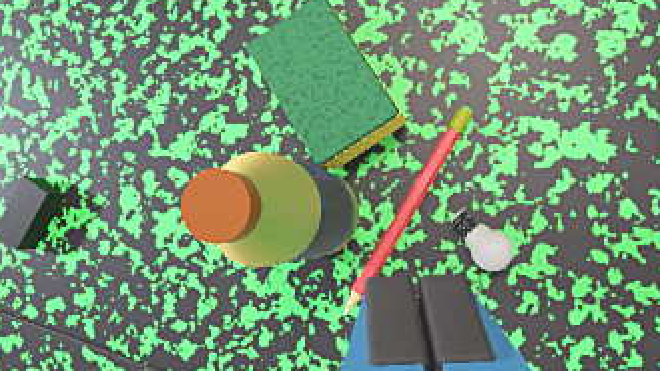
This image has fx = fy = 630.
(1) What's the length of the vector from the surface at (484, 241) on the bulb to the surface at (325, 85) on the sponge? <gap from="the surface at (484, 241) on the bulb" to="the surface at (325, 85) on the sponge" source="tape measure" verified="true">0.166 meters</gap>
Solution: 0.166 meters
